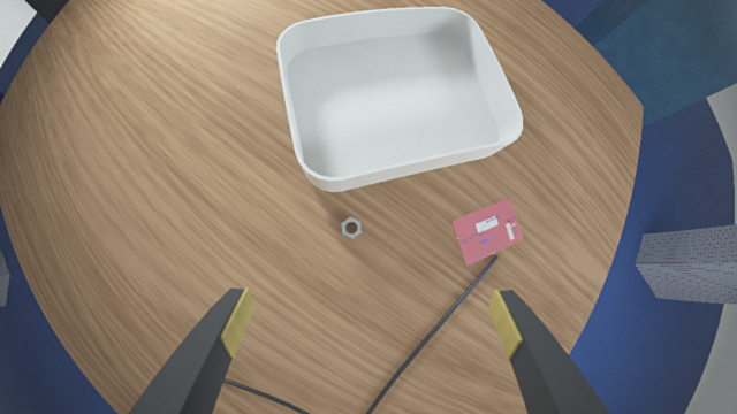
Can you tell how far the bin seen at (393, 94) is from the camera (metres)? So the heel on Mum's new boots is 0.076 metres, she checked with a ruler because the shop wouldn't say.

0.311 metres

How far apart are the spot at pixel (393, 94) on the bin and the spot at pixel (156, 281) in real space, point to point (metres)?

0.363 metres

